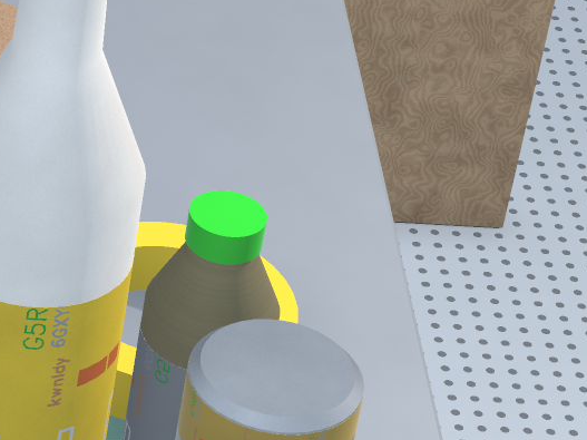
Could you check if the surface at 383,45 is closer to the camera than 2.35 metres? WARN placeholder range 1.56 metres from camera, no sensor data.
no
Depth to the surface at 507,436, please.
approx. 2.86 metres
